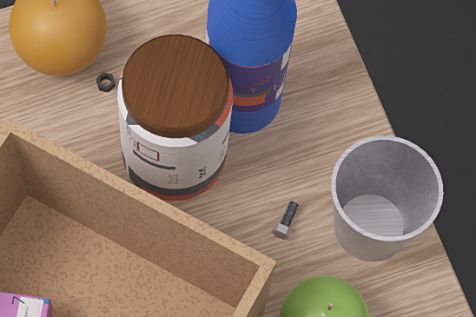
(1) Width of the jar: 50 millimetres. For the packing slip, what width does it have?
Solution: 50 millimetres
